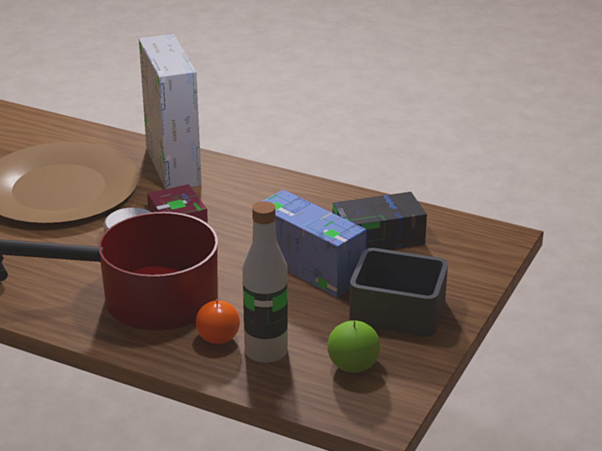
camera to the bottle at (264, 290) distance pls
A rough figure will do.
approximately 6 ft
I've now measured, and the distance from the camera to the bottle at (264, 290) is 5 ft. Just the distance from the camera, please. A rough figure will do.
5 ft
